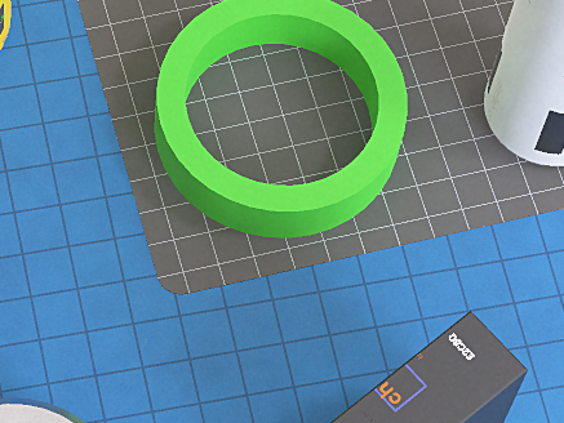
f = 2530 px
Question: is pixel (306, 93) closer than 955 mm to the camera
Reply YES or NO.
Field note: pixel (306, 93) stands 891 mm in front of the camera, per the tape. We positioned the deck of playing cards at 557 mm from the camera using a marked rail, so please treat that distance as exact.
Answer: YES

